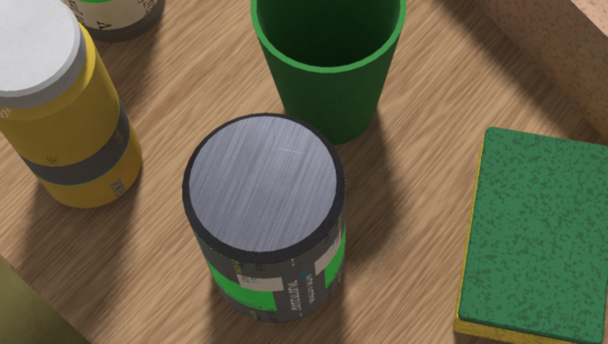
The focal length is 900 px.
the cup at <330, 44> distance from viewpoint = 52.9 cm
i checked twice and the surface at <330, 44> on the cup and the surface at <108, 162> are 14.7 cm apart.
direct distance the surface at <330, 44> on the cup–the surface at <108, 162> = 14.7 cm
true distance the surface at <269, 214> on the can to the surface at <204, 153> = 4.2 cm
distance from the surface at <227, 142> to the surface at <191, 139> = 12.9 cm
